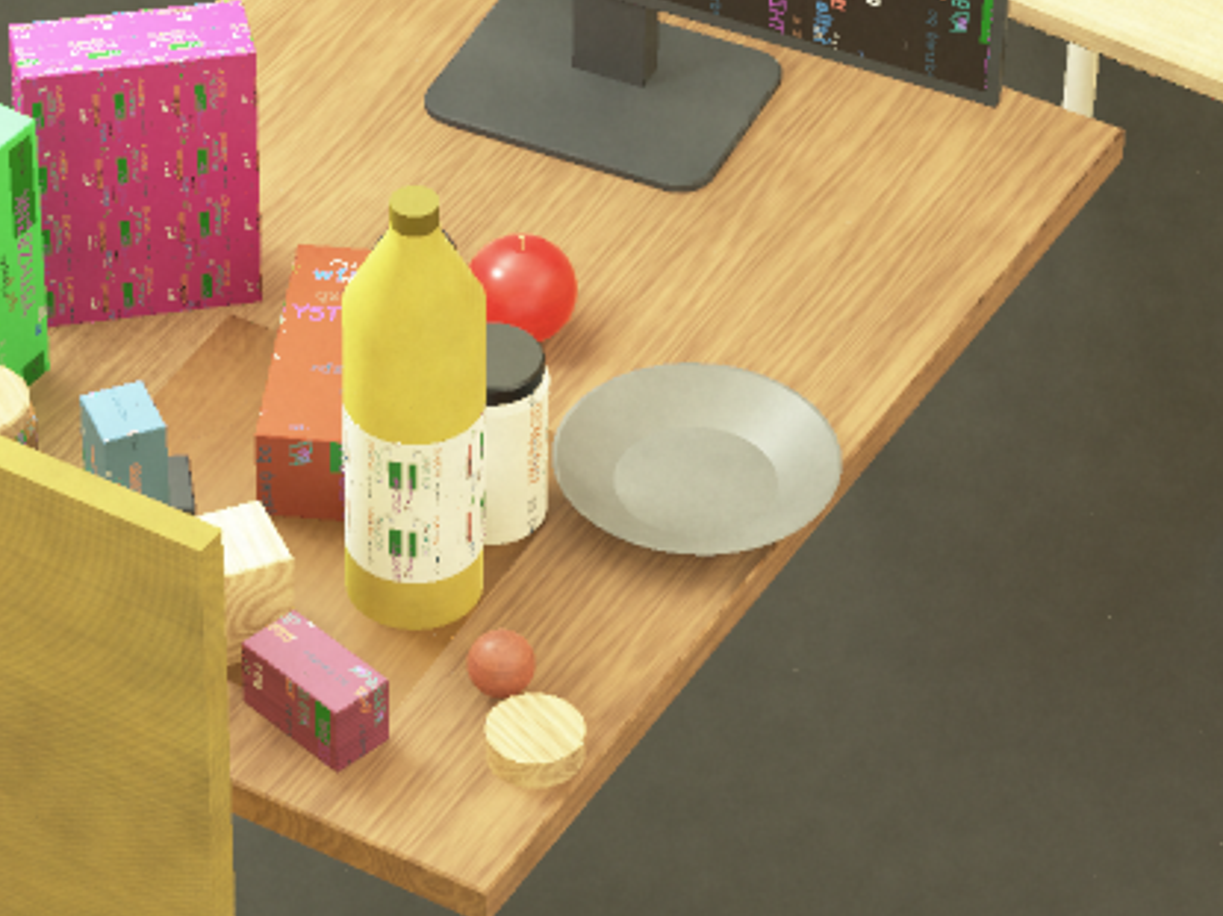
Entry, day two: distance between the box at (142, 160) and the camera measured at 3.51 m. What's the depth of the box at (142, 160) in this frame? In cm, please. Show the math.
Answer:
Depth = 351.0 cm (your figure)
There's nothing to calculate: the depth is 351.0 cm.
